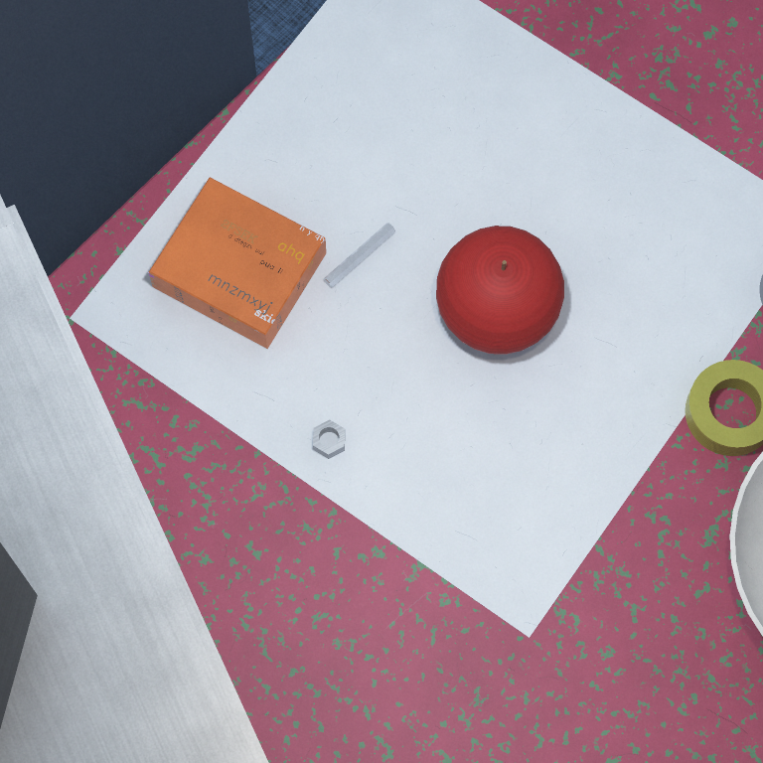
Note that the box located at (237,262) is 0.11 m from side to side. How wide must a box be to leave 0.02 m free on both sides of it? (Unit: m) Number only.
0.15

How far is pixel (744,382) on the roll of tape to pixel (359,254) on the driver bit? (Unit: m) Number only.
0.32

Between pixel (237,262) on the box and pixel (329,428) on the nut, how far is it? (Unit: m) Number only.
0.15

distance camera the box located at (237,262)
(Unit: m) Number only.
1.65

